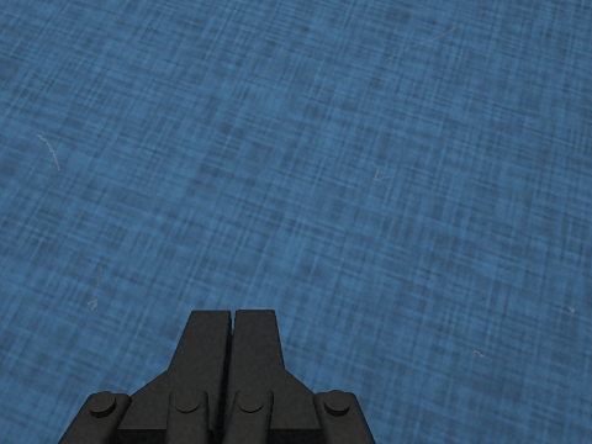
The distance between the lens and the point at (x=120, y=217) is 6 in.
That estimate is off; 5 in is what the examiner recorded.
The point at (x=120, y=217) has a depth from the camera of 5 in.
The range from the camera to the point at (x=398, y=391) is 5 in.
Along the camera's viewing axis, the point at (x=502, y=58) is 6 in out.
